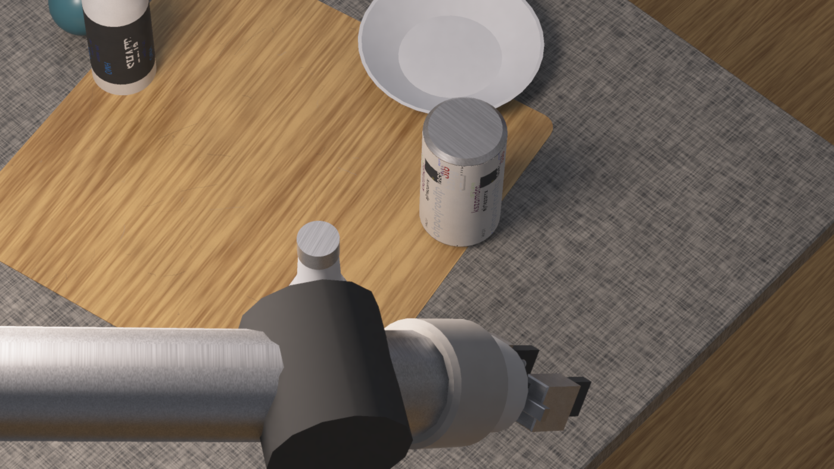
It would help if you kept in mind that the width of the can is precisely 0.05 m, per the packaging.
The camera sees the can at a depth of 1.46 m.
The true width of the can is 0.05 m.
